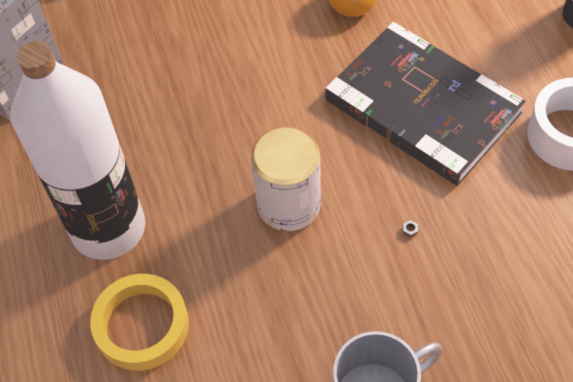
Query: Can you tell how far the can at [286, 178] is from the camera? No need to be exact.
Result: Approximately 0.97 m
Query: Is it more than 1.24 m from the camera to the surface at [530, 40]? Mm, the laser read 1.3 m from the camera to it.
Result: Yes
